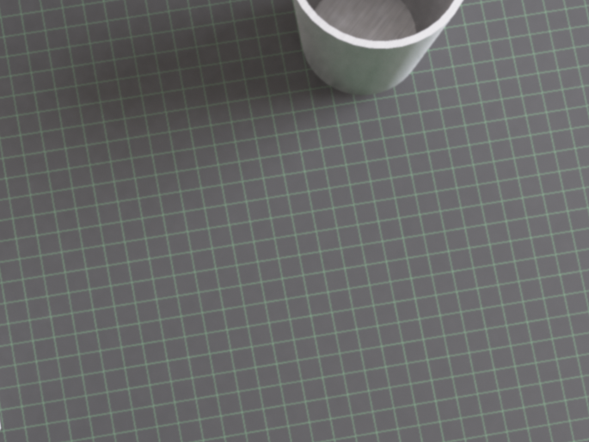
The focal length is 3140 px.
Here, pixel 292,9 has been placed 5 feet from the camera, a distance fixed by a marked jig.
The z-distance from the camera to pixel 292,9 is 5 feet.
